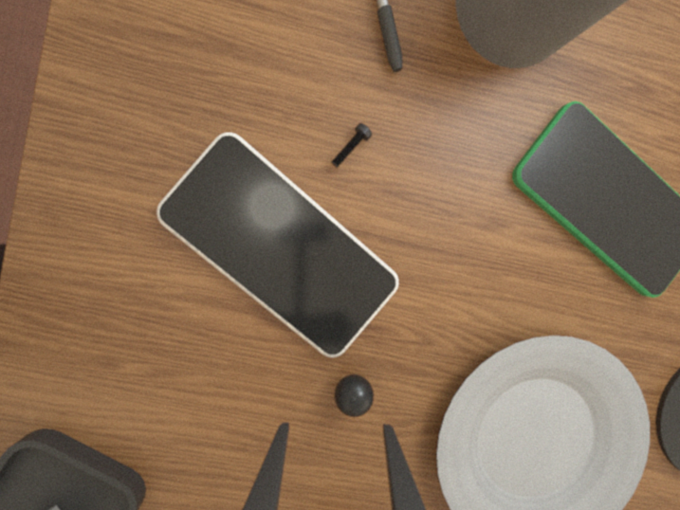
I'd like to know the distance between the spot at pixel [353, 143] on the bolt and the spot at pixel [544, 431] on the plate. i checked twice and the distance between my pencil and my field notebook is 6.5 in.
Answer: Just about 9.5 in.
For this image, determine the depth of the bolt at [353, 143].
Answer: Roughly 8.3 in.
